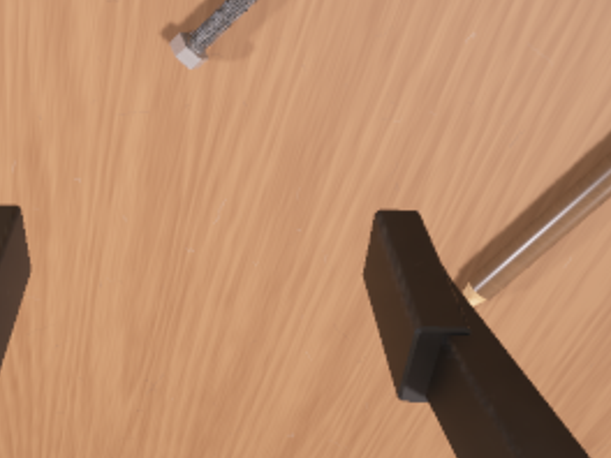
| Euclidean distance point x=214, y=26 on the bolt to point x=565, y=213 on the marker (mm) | 160 |
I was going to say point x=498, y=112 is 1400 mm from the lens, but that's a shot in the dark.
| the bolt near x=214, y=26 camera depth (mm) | 218 |
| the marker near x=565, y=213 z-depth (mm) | 286 |
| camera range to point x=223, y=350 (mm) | 340 |
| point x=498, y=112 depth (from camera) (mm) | 264 |
